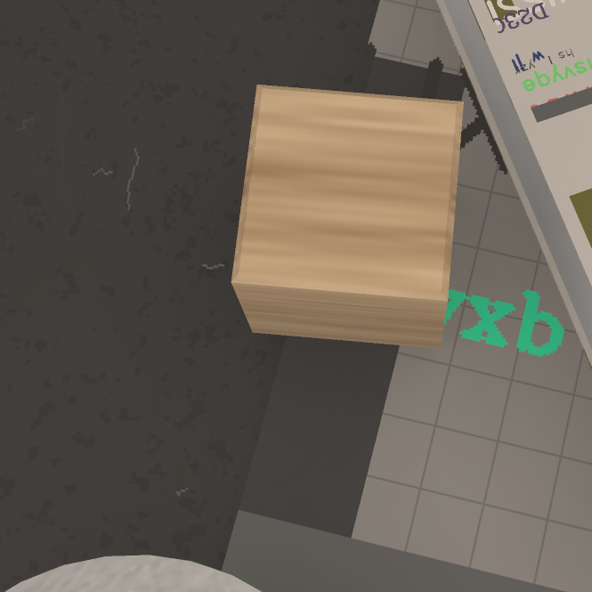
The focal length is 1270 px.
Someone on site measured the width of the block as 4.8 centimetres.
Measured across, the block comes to 4.8 centimetres.
